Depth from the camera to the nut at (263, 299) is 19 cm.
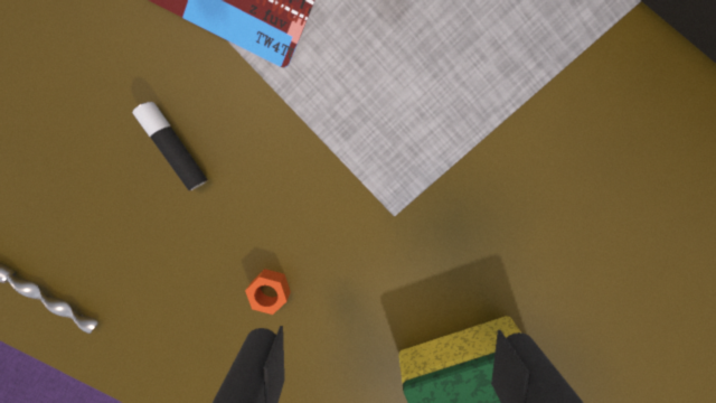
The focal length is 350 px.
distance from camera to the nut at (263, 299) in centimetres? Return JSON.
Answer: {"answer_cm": 19}
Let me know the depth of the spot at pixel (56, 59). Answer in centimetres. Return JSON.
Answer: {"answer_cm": 17}
